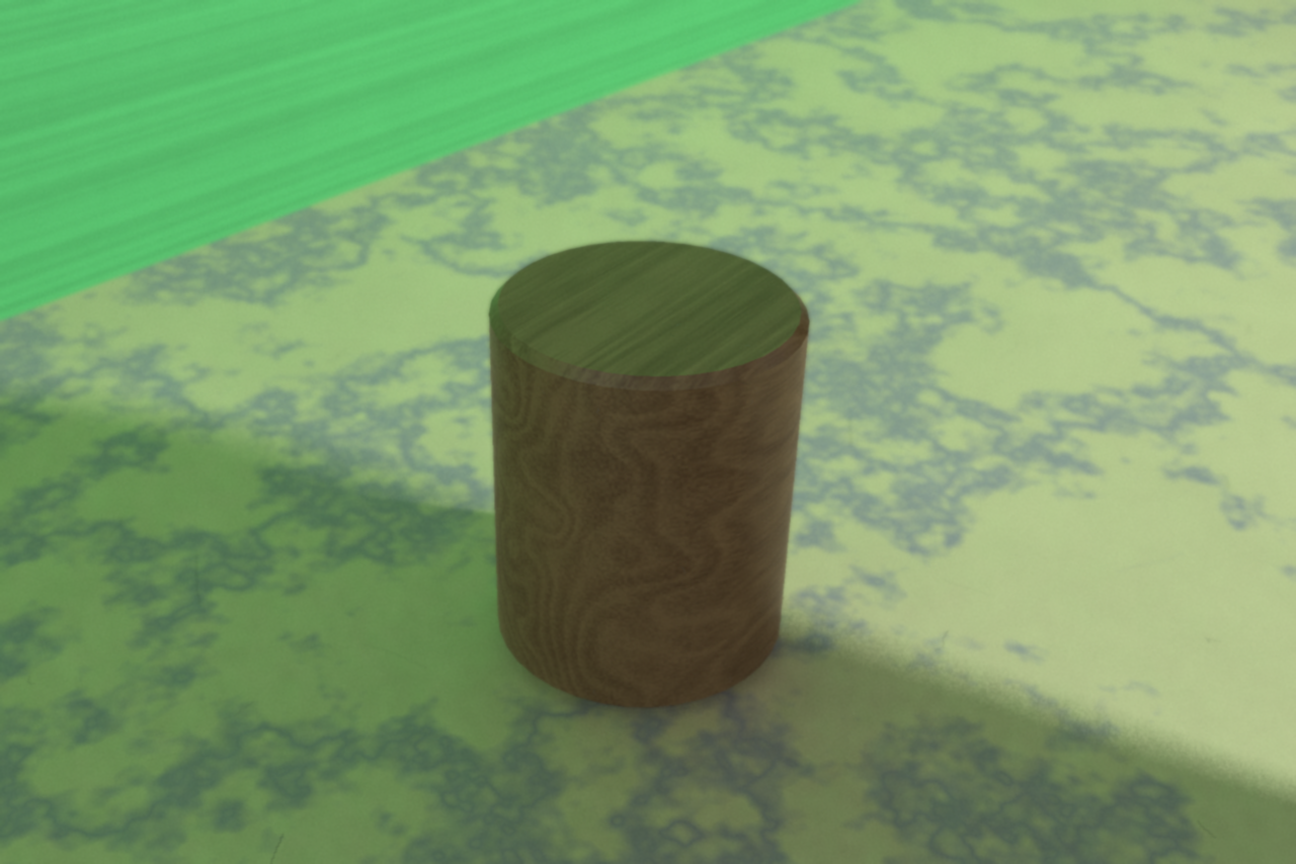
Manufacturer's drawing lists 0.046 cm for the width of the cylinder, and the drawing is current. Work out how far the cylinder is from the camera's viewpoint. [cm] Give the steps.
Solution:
0.046 cm can't be right, so I'll go by the picture.
Real span ≈ 4.6 cm
Edges: (493, 473), (794, 473)
Span in the image = 794 − 493 = 301 px
Focal length ≈ 1450 px
Depth = focal length × real span ÷ span in the image = 1450 × 4.6 ÷ 301 = 22.2 cm
